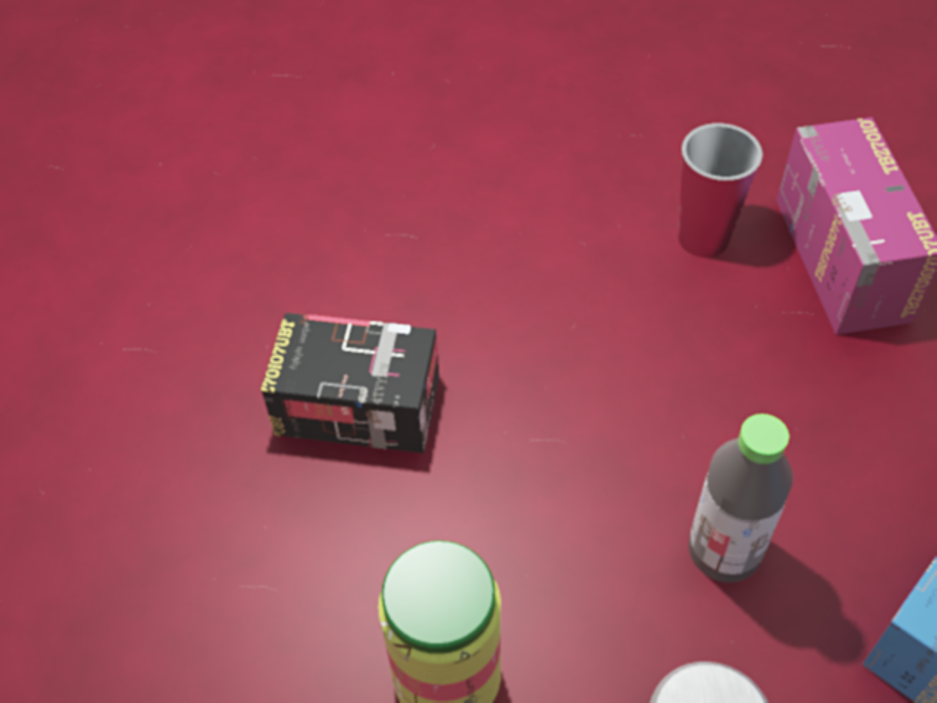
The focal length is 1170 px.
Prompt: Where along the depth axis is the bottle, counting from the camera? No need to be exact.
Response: Maybe 79 centimeters.

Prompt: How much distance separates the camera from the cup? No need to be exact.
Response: 100 centimeters, roughly.

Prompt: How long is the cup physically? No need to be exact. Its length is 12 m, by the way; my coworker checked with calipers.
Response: 12 m can't be right. It looks like about 12 centimeters.

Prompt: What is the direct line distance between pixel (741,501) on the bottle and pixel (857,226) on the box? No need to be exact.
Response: Straight line: 30 centimeters.

